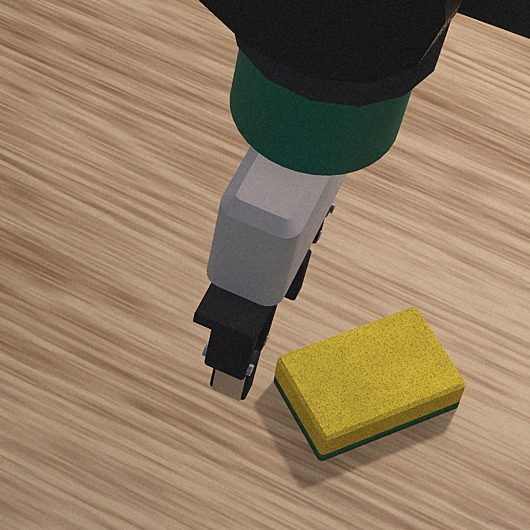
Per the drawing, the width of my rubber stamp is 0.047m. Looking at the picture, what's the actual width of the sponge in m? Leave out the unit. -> 0.063
